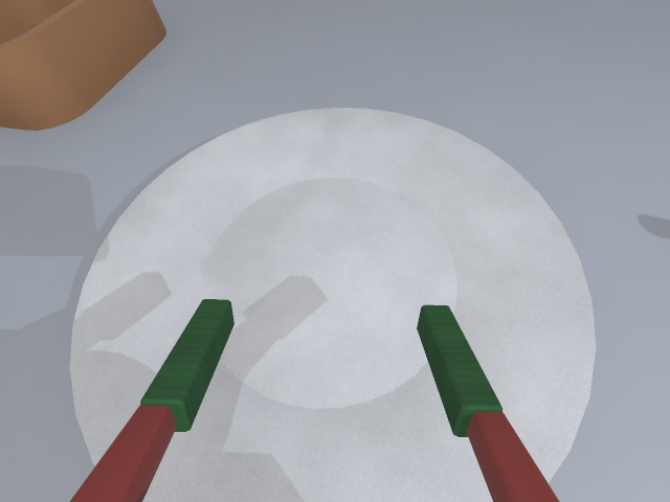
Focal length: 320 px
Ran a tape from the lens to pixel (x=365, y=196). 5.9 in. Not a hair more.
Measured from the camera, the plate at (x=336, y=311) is 4.7 in away.
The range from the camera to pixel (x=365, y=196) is 5.9 in.
